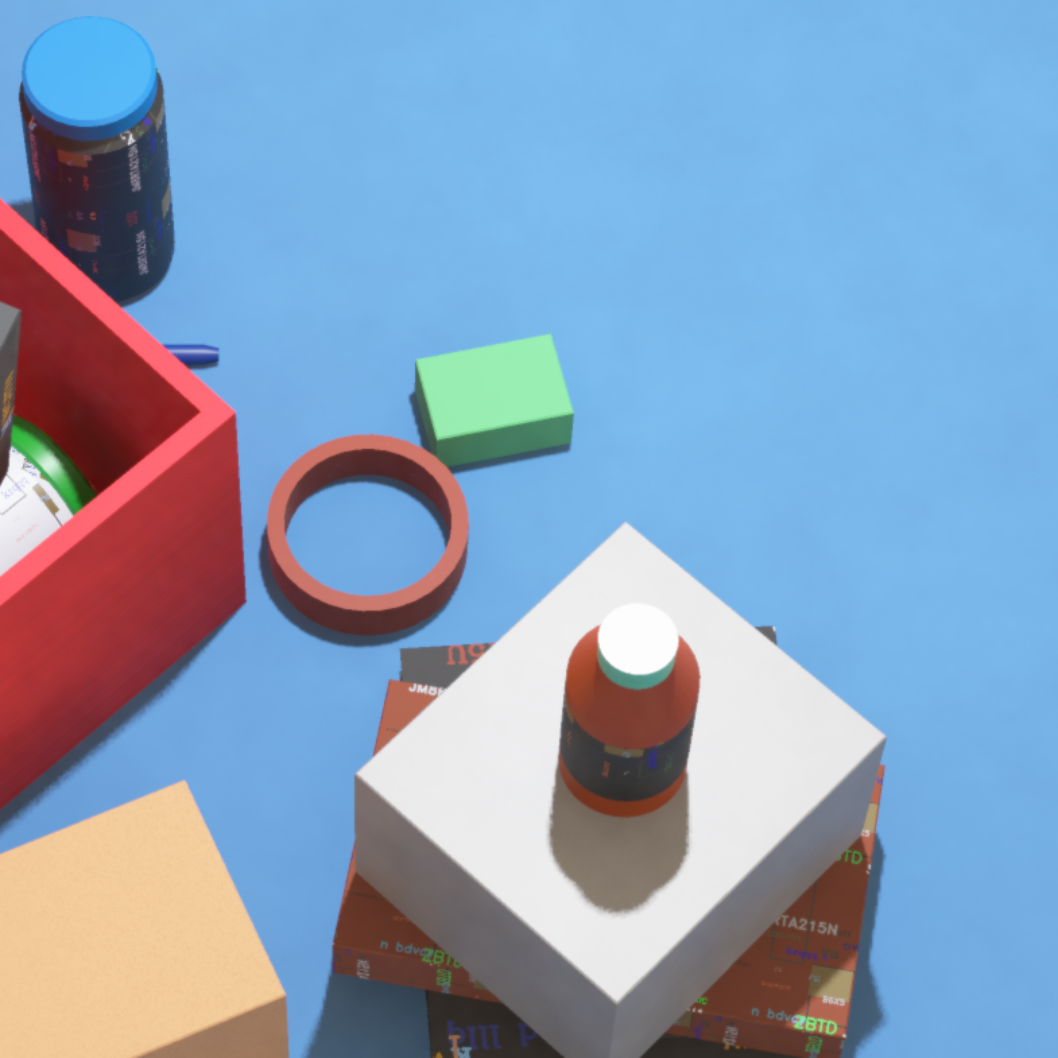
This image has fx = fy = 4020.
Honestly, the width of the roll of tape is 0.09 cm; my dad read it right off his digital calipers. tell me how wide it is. Roughly 0.09 metres. The 0.09 cm figure must have the wrong number or unit.
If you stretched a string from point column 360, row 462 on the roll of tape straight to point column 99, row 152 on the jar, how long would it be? 0.19 metres.
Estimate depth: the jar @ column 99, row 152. 1.79 metres.
